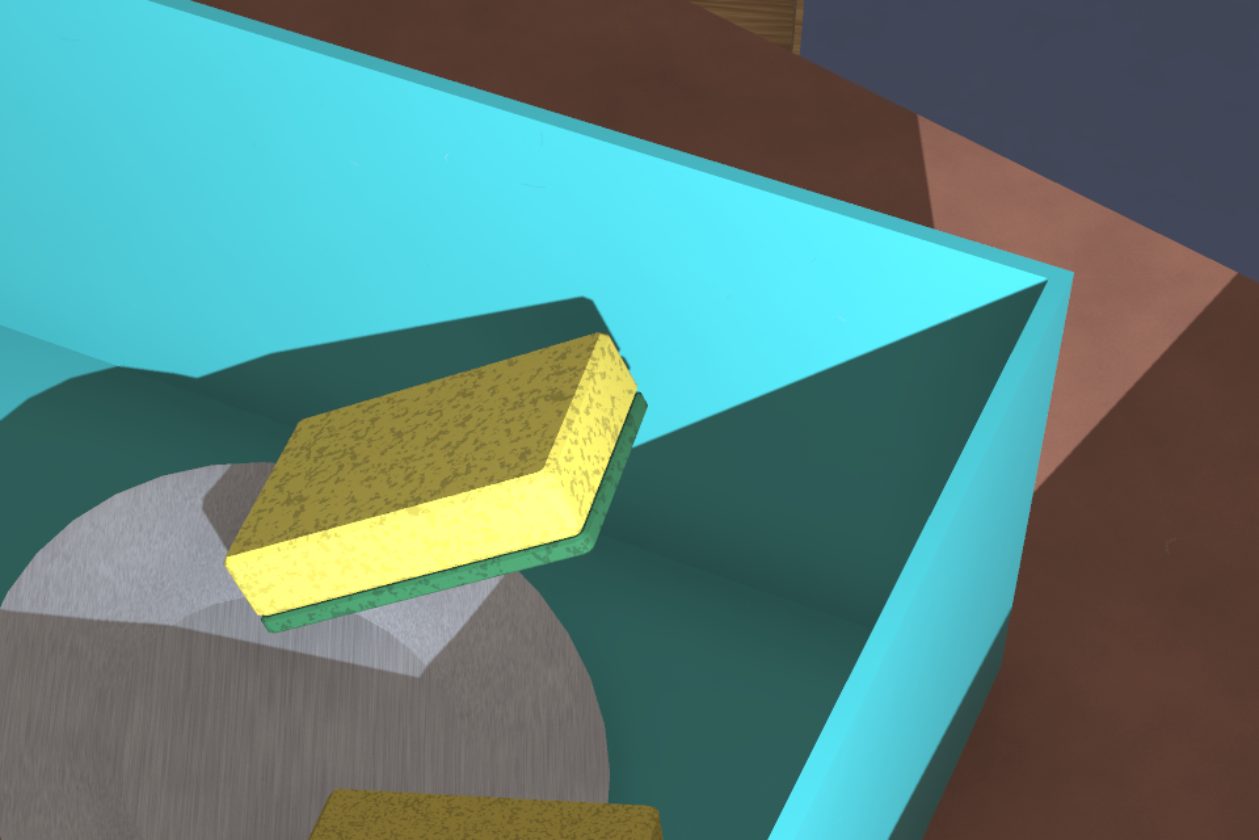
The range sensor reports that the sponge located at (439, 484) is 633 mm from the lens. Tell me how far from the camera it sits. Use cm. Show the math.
Depth: about 63.3 cm, as given
No estimate is needed, so the answer is 63.3 cm.
